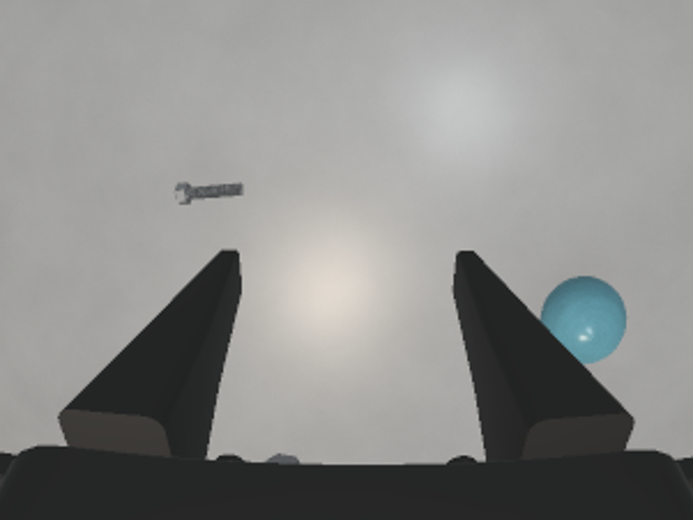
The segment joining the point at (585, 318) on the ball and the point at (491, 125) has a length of 0.093 m.
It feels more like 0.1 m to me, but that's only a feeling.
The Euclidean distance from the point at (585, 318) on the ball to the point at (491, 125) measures 0.093 m.
